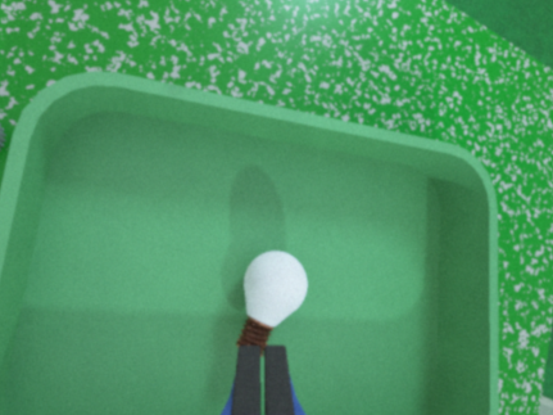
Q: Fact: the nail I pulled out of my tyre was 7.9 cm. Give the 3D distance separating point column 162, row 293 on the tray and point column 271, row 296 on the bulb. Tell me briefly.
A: About 6.4 cm.
